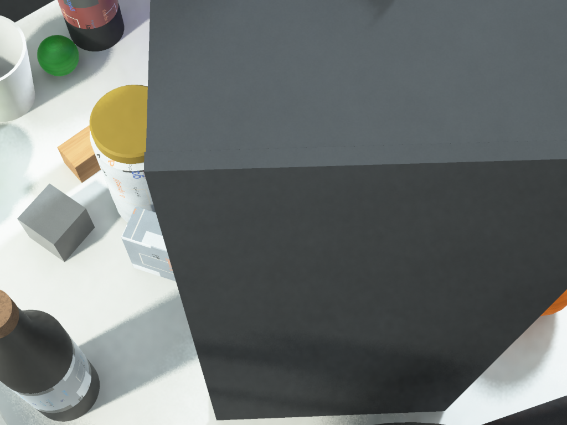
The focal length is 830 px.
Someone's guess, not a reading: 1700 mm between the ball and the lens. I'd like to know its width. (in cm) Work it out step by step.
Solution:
Distance from the camera ~ 86.2 cm
Edges: (37, 55), (78, 55)
Size in pixels = 78 - 37 = 41 px
Actual size = distance from the camera * size in pixels / focal length = 86.2 * 41 / 830 = 4.3 cm
